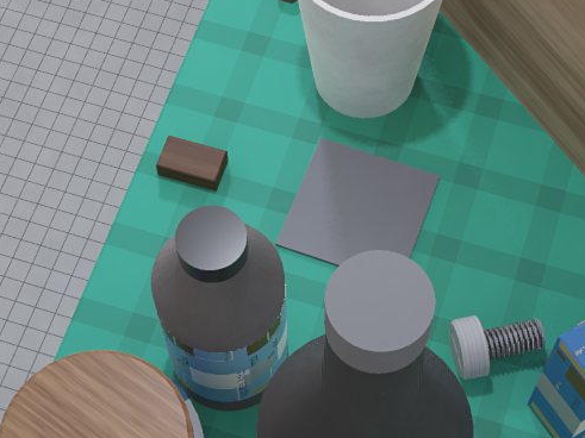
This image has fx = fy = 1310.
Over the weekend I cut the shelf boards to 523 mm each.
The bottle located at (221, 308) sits 559 mm from the camera.
